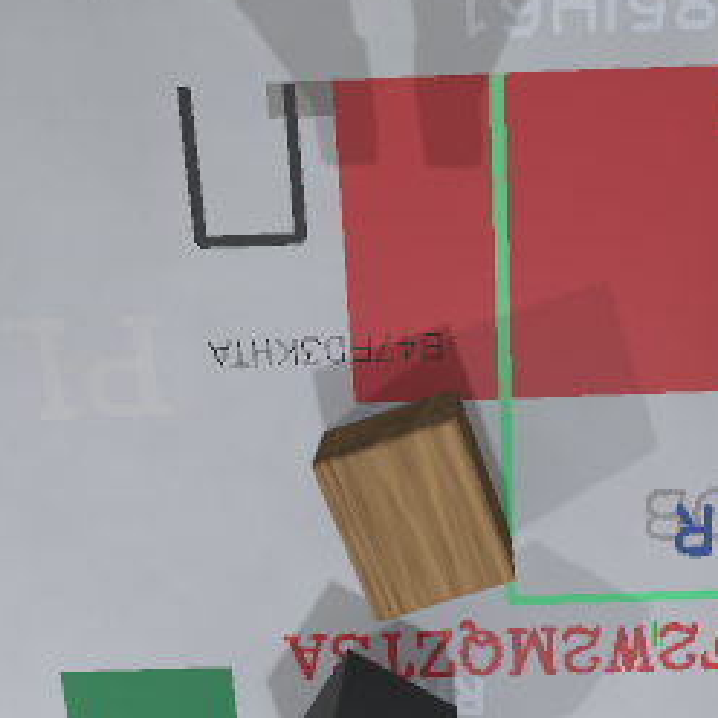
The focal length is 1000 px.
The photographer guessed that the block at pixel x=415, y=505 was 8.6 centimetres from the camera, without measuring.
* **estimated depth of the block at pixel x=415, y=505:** 19.5 centimetres
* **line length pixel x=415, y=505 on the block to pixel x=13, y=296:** 9.4 centimetres
